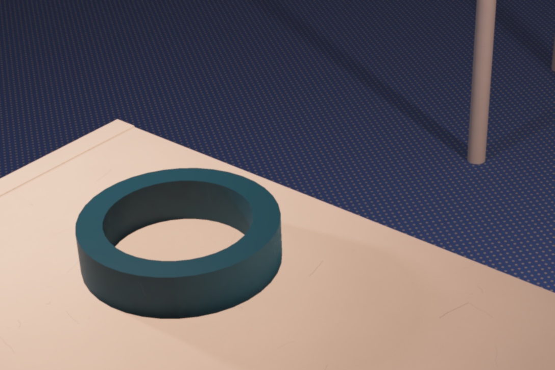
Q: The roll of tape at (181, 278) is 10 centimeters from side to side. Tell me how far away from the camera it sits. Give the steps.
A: True size = 10.0 cm (from the question)
Edges: (78, 253), (280, 233)
Size in pixels = √((280 - 78)² + (253 - 233)²) = 203 px
Focal length ≈ 1150 px
Depth = focal length · true size / size in pixels = 1150 · 10.0 / 203 = 56.7 cm
